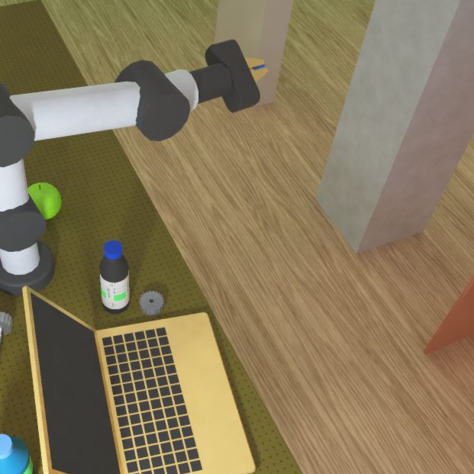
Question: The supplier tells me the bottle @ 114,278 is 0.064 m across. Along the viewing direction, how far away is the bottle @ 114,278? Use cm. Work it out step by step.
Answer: Real size ≈ 6.4 cm (from the question)
Edge pixels: (100, 277), (128, 276)
Size in pixels = √((128 − 100)² + (277 − 276)²) = 28 px
Focal length ≈ 650 px
Depth = focal length × real size ÷ size in pixels = 650 × 6.4 ÷ 28 = 148.6 cm
